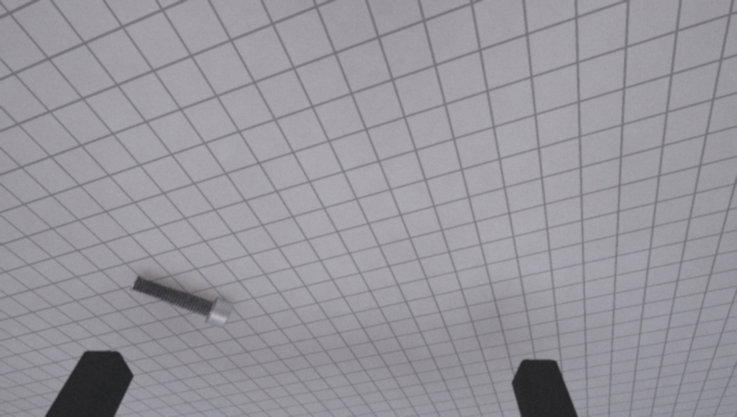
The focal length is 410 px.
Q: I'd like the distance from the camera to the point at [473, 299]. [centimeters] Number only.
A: 14.7
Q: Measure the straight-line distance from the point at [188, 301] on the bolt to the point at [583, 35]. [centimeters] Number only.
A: 13.4
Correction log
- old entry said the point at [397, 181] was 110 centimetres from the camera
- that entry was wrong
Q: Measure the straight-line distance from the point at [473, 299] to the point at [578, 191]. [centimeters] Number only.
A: 5.3
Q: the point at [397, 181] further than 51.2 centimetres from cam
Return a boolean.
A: False
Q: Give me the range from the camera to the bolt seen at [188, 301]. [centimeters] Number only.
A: 13.7
